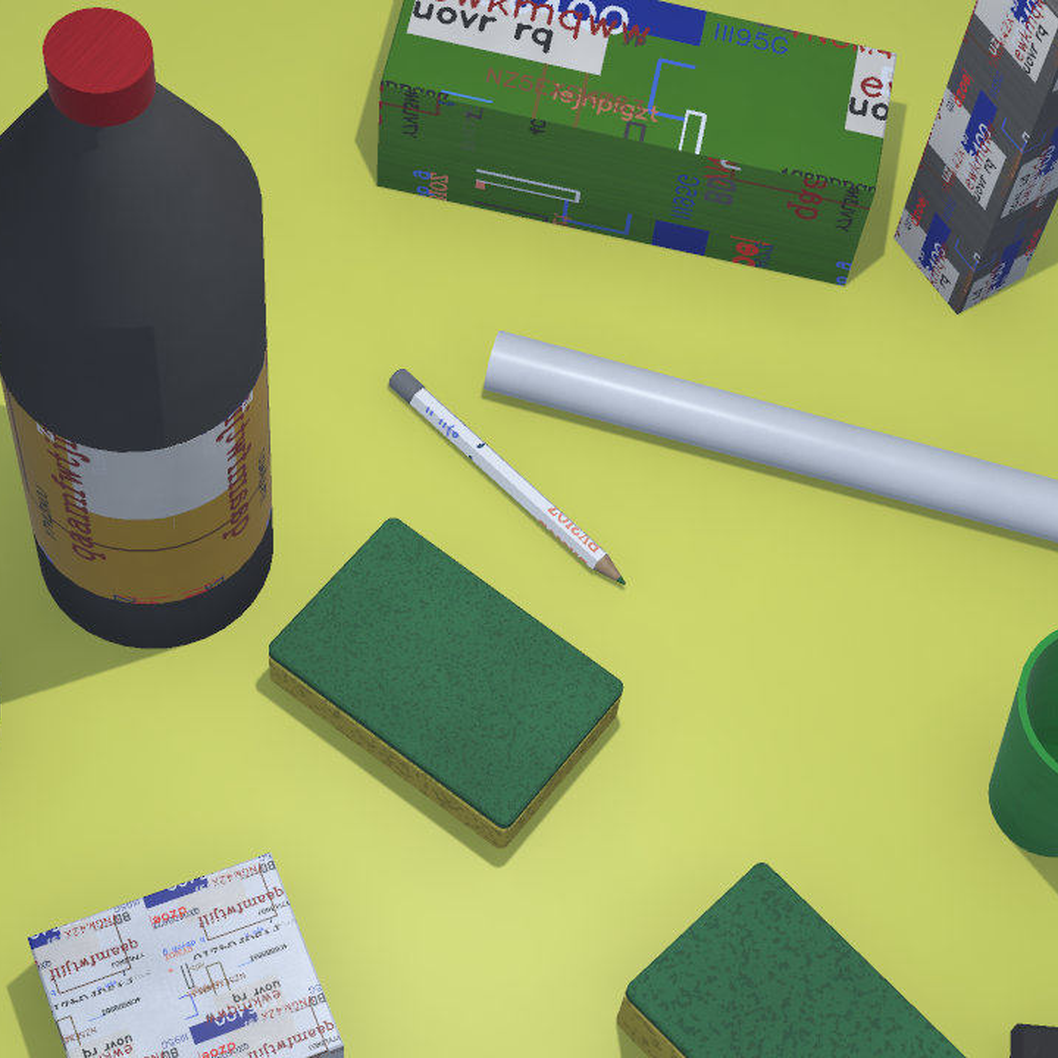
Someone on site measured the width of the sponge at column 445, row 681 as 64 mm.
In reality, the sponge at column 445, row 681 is 64 mm wide.
